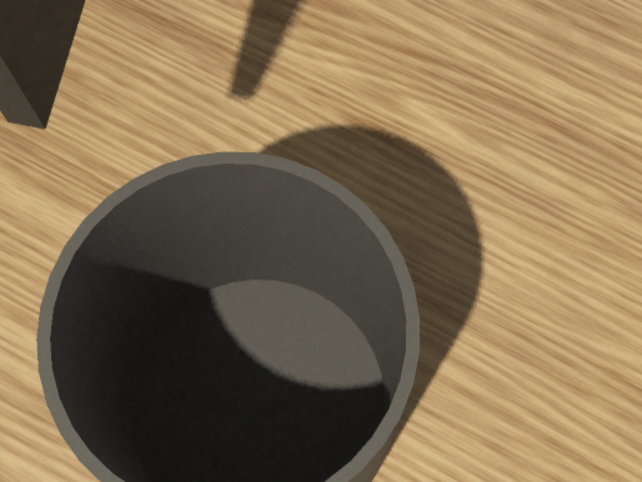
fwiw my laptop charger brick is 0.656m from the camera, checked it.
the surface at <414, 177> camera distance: 0.367m
